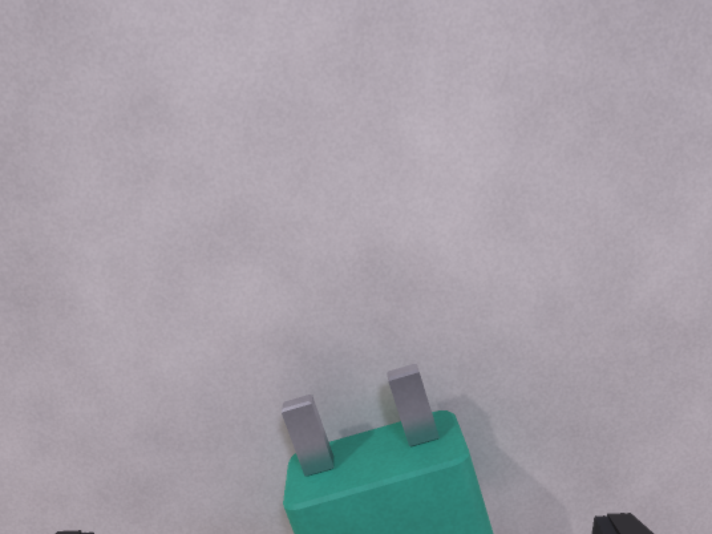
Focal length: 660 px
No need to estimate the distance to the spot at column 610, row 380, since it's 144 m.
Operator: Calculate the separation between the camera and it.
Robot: Roughly 144 mm. The 144 m figure must have the wrong number or unit.
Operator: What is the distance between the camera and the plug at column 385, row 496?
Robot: 125 mm
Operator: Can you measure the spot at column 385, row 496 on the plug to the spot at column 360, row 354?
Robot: 30 mm
